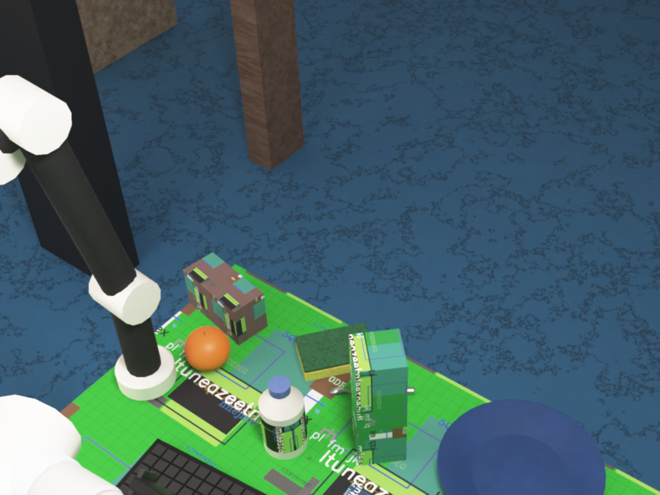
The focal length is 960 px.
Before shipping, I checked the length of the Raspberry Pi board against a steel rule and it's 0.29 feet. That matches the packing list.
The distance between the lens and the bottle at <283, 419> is 4 feet.
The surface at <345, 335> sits 5 feet from the camera.
